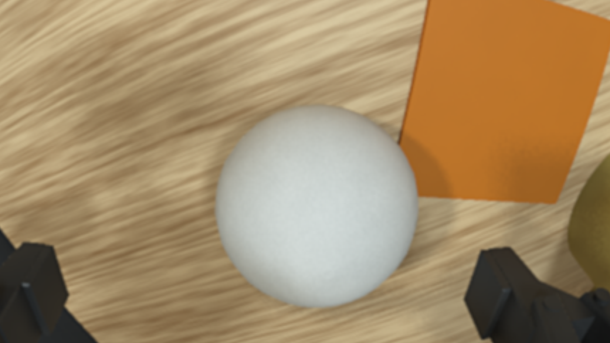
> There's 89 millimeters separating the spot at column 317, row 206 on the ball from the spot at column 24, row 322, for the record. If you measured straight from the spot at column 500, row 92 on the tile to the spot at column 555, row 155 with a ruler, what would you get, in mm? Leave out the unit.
54
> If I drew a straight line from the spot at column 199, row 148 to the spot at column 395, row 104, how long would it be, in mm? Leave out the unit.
90
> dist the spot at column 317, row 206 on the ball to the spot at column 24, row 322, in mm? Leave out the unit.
89
